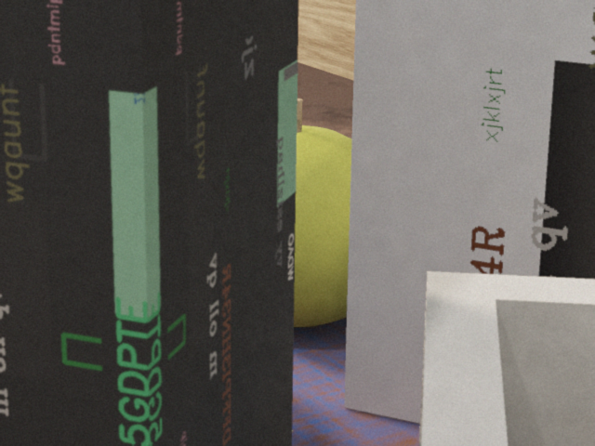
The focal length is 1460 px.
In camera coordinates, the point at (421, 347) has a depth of 0.39 meters.
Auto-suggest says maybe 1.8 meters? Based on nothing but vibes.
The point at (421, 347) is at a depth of 0.39 meters.
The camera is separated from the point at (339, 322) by 0.47 meters.
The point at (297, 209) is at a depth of 0.43 meters.
